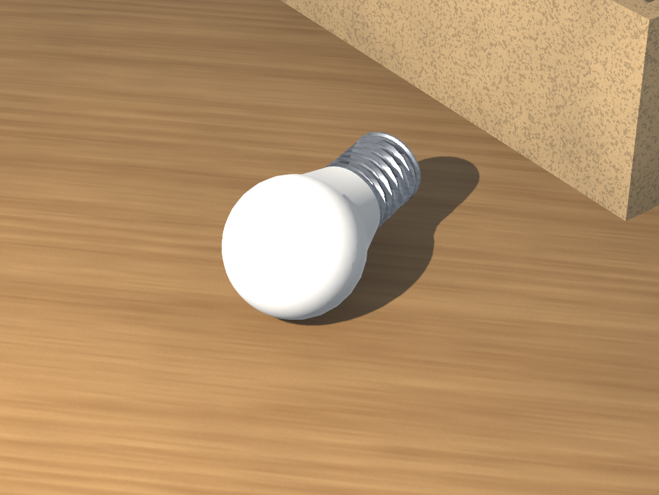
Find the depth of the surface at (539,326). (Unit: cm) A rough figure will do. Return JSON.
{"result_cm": 53}
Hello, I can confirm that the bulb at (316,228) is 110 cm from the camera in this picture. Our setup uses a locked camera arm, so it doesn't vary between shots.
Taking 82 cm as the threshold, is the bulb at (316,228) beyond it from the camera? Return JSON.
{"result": true}
